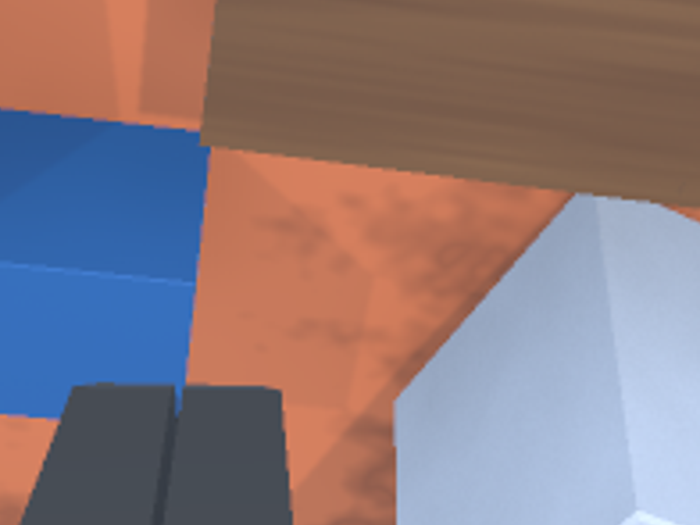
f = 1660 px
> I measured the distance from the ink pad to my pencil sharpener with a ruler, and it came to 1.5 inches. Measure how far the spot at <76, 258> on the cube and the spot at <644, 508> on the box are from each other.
About 3.3 inches.
